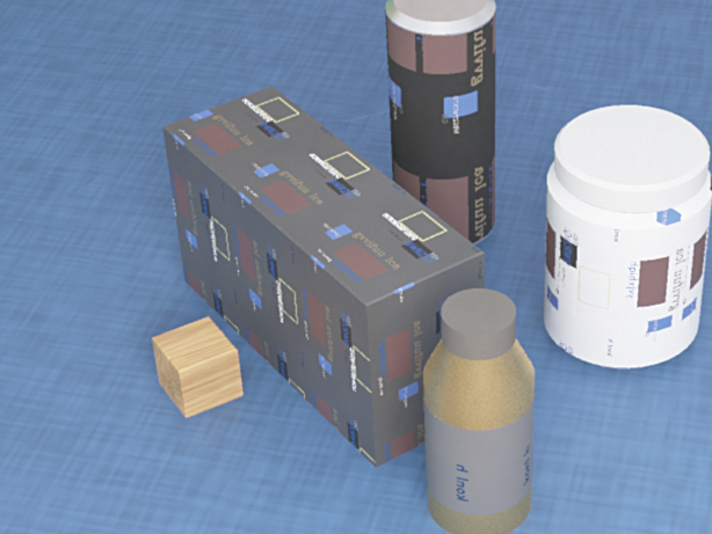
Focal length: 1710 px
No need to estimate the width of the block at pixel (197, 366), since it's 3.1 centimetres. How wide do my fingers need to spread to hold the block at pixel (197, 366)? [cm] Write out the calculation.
True span ≈ 3.1 cm (given)
Answer: 3.1 cm
